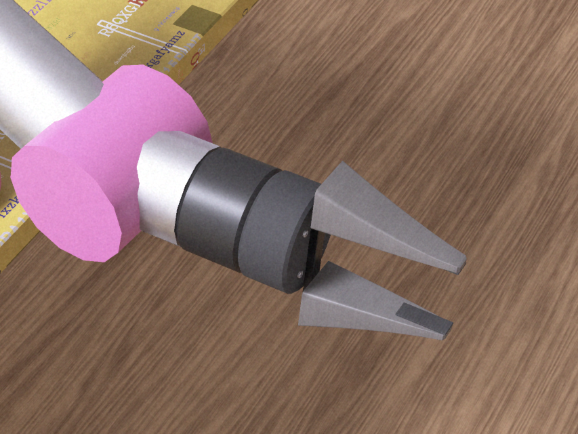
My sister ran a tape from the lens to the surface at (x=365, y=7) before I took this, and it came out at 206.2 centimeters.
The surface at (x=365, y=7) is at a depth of 206.2 centimeters.
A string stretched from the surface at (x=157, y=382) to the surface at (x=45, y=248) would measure 24.1 centimeters.
